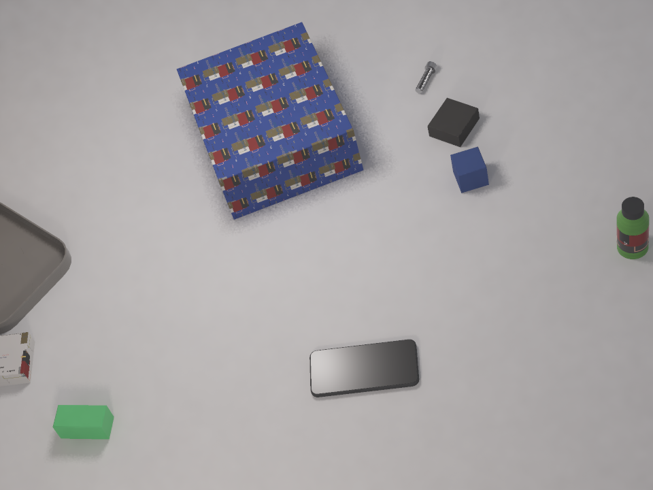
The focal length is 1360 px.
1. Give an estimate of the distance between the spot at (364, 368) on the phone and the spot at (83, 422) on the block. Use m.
0.39 m
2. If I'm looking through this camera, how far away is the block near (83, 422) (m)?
1.87 m
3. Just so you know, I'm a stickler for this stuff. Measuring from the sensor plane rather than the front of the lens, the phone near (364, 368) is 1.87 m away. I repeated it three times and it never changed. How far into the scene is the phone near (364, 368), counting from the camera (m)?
1.87 m
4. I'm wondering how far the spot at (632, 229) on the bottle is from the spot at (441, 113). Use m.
0.38 m
